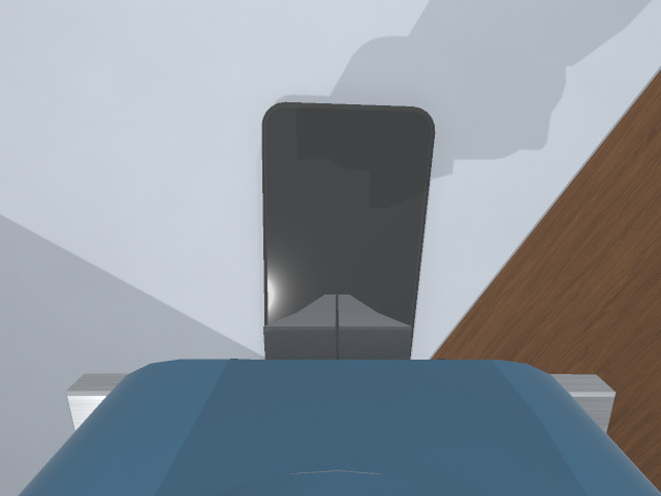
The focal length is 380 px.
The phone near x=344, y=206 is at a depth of 16 cm.
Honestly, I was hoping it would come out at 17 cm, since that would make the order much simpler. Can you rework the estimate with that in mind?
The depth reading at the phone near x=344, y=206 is 16 cm.
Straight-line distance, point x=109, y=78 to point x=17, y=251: 9 cm.
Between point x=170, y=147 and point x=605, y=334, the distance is 122 cm.
